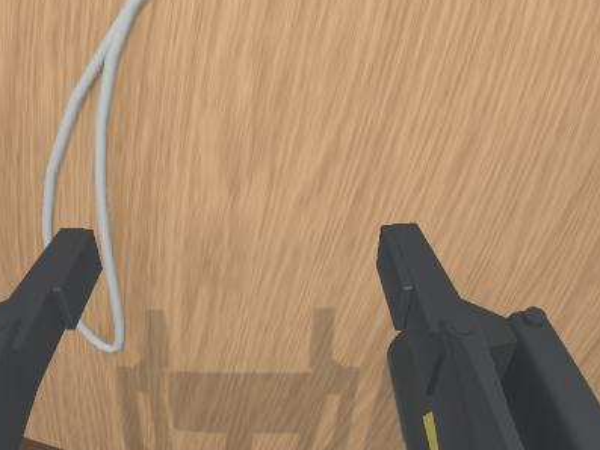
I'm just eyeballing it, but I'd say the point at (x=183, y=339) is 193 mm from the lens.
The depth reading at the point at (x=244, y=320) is 259 mm.
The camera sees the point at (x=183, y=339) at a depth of 266 mm.
